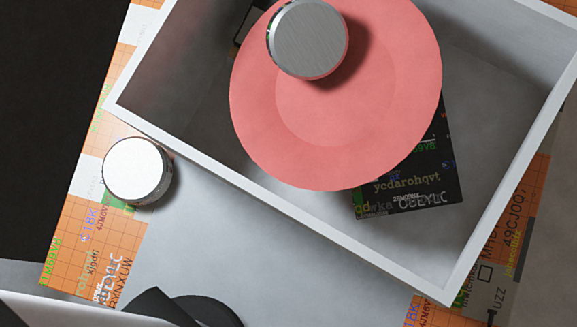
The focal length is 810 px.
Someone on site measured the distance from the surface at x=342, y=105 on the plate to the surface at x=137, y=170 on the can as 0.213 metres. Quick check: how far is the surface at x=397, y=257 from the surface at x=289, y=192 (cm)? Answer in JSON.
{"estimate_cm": 11.3}
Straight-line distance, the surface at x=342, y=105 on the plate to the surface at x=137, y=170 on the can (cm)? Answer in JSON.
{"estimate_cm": 21.3}
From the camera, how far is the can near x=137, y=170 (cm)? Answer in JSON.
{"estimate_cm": 73.7}
